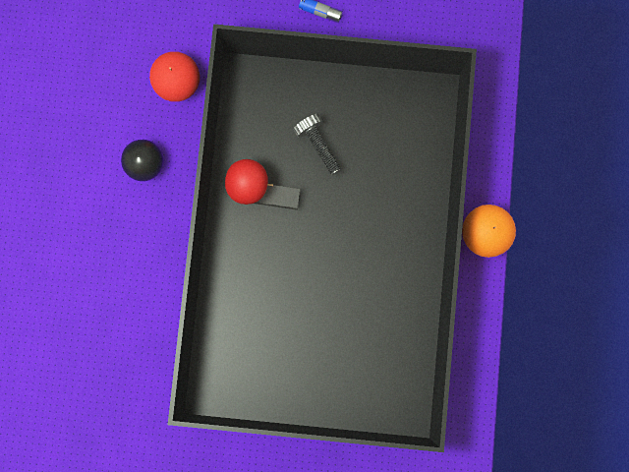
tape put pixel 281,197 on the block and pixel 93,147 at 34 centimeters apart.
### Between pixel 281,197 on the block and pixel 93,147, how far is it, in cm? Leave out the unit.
34

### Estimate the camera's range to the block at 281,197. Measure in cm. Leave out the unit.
150

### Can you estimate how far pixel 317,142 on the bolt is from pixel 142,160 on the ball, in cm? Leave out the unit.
29

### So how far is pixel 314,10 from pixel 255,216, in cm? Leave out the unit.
37

